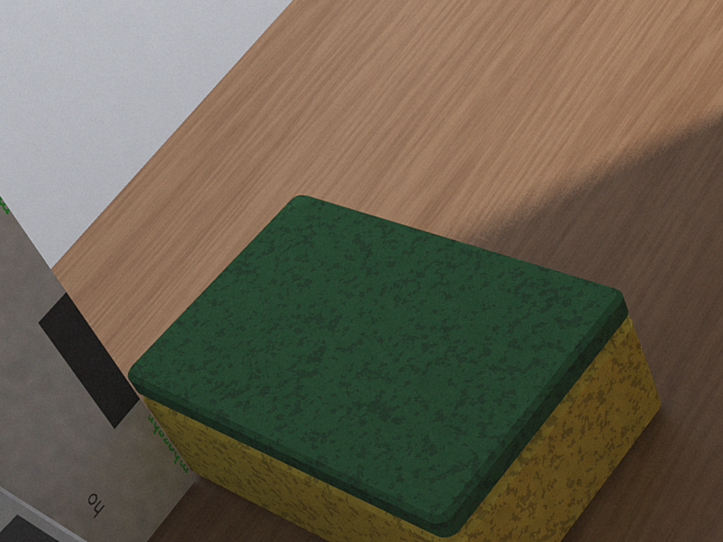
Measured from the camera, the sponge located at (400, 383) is 10.9 inches away.
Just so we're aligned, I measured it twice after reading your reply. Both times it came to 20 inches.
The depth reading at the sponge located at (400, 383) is 20 inches.
